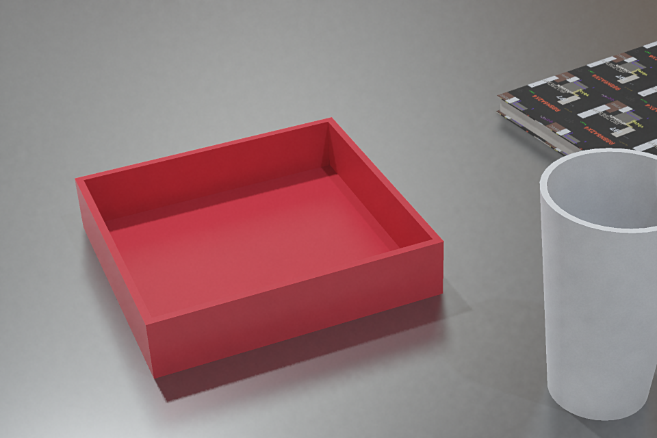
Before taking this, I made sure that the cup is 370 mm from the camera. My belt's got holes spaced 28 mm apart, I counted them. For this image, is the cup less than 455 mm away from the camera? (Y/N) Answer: Y.
